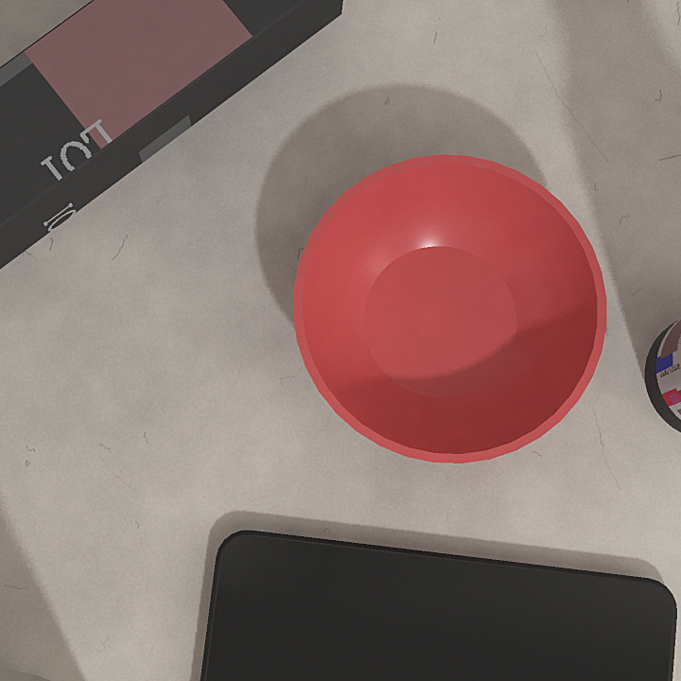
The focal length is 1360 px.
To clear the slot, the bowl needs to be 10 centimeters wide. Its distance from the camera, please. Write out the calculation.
Actual size ≈ 10.1 cm
Endpoints: (293, 308), (605, 308)
Size in the image = 605 - 293 = 312 px
Distance from the camera = focal length * actual size / size in the image = 1360 * 10.1 / 312 = 44.0 cm
